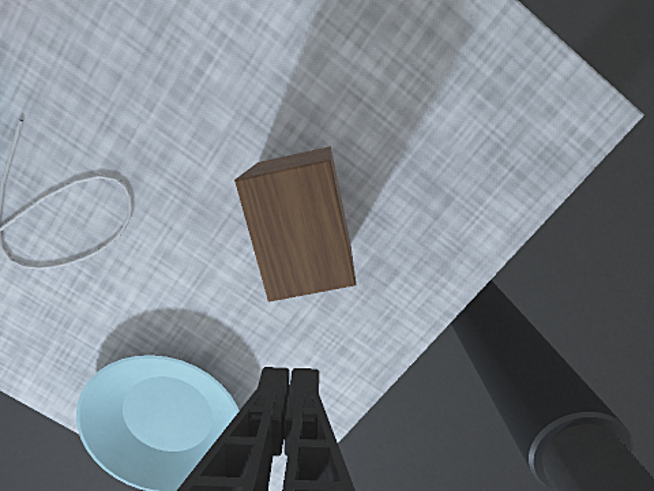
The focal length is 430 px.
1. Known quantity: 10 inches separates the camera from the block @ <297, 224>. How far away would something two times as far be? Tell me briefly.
It works out to 20 inches.
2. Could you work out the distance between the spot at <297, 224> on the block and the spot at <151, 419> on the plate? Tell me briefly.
It comes to 10.5 inches.
